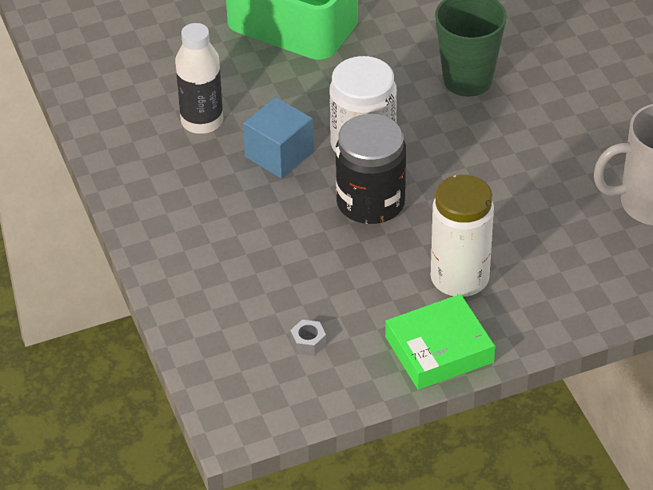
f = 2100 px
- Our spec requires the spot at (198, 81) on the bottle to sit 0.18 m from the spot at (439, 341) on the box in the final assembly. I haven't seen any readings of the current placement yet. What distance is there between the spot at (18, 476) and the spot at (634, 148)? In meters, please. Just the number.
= 1.36
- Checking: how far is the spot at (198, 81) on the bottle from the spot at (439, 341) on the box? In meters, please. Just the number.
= 0.42
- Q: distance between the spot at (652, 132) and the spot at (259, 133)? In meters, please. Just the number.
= 0.43
